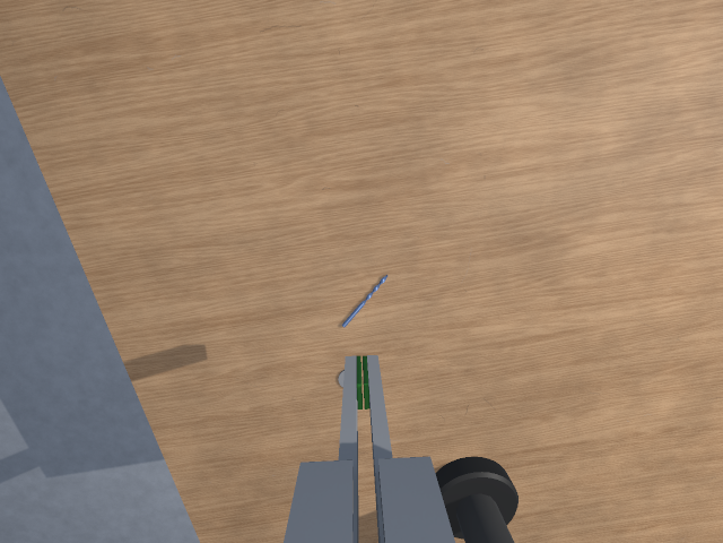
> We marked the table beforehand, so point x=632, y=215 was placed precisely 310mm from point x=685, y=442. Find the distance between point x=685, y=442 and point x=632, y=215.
310mm.
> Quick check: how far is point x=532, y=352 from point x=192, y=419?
384mm.
